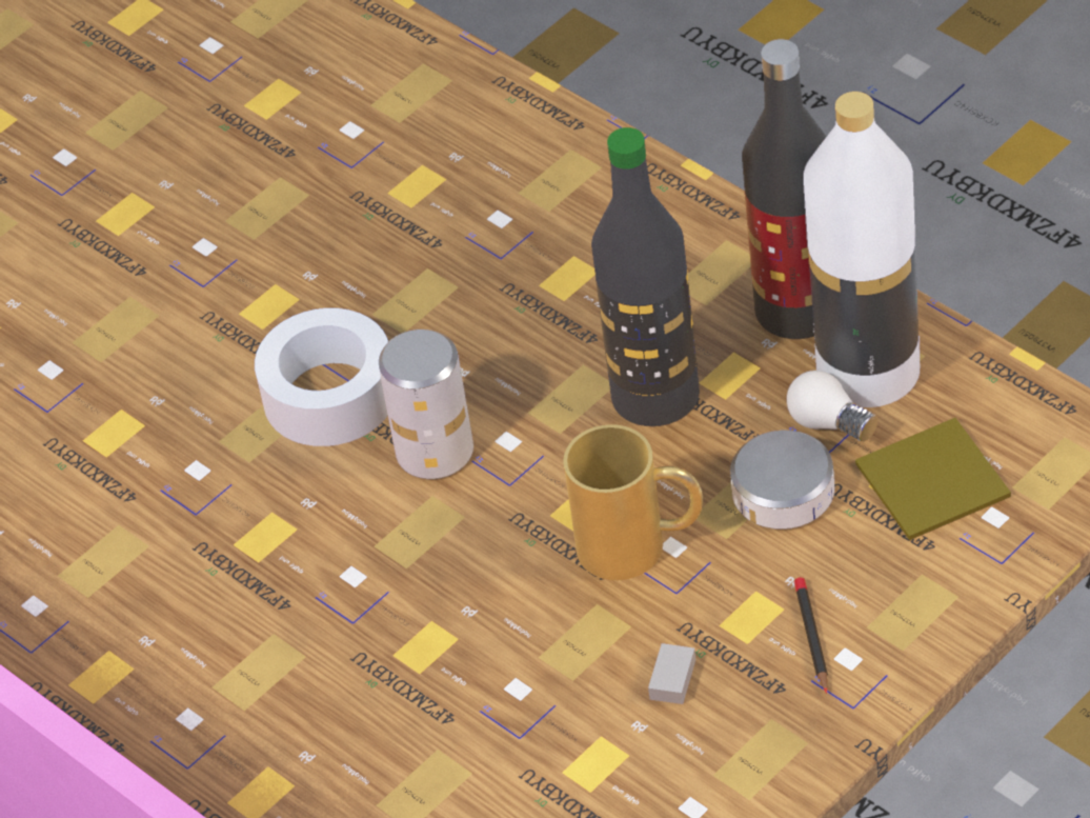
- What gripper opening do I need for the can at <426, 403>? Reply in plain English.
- Somewhere near 0.07 metres.
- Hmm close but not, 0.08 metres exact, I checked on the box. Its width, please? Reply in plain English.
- 0.08 metres wide.
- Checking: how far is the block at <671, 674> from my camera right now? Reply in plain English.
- The camera is 3.71 metres from the block at <671, 674>.
